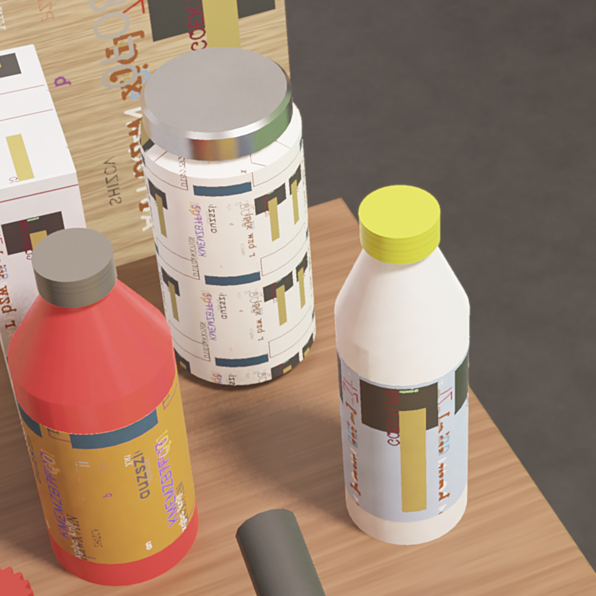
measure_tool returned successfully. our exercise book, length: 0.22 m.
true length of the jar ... 0.16 m.
